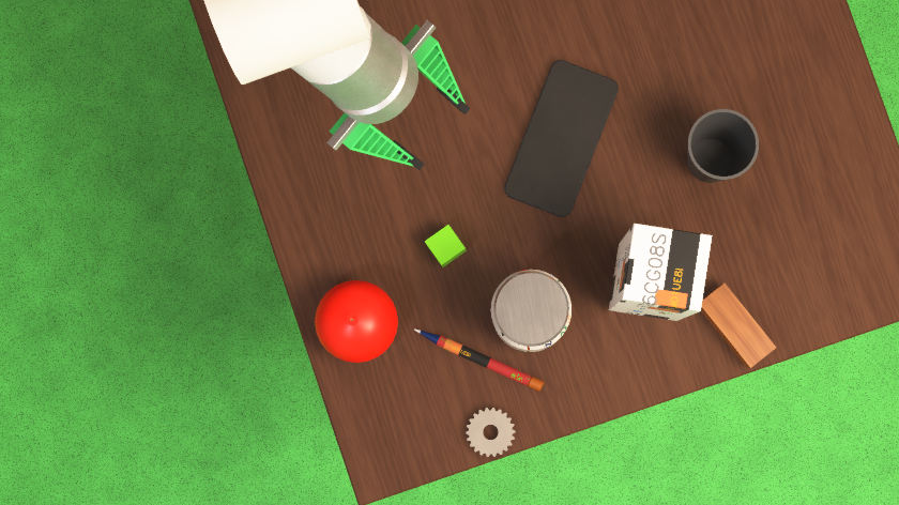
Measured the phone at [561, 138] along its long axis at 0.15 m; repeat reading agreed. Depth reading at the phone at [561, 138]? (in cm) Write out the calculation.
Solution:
True span ≈ 15.0 cm (your figure)
Edge pixels: (534, 207), (587, 69)
Span in the image = √((587 - 534)² + (207 - 69)²) = 148 px
Focal length ≈ 1500 px
Depth = focal length × true span / span in the image = 1500 × 15.0 / 148 = 152.0 cm
